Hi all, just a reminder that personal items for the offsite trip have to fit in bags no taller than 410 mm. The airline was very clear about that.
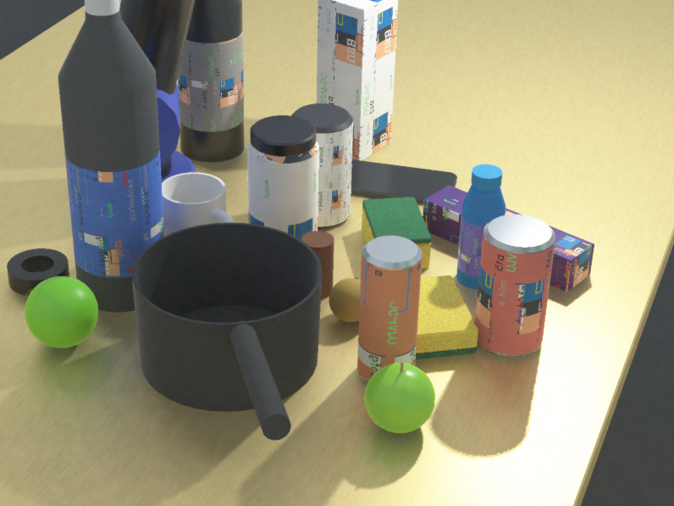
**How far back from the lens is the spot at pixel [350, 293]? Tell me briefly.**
The depth of the spot at pixel [350, 293] is 1296 mm.

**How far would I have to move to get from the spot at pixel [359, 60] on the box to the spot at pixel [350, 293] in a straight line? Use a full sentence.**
The segment joining the spot at pixel [359, 60] on the box and the spot at pixel [350, 293] has a length of 352 mm.

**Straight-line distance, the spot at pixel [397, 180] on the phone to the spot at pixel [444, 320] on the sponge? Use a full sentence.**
From the spot at pixel [397, 180] on the phone to the spot at pixel [444, 320] on the sponge it is 310 mm.

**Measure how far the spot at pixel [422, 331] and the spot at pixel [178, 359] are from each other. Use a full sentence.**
Going straight from the spot at pixel [422, 331] to the spot at pixel [178, 359] covers 233 mm.

